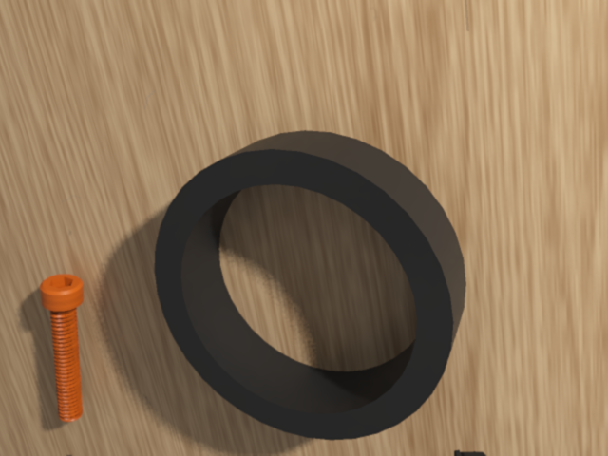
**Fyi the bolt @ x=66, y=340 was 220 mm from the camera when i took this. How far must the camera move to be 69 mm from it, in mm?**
It works out to 151 mm.

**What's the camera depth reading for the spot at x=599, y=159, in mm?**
The camera is 139 mm from the spot at x=599, y=159.

